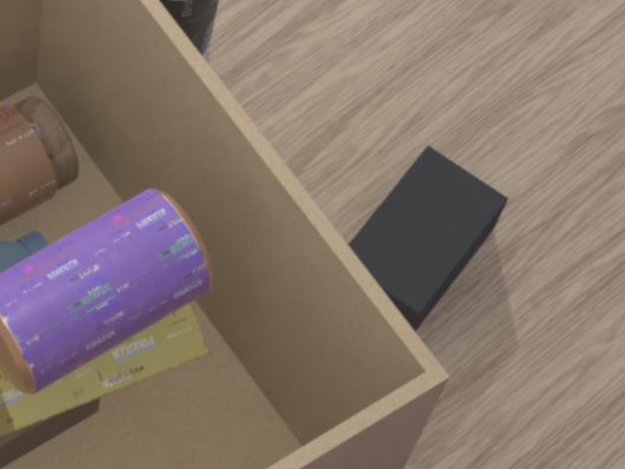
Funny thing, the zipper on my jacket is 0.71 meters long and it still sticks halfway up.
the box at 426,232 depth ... 1.4 meters
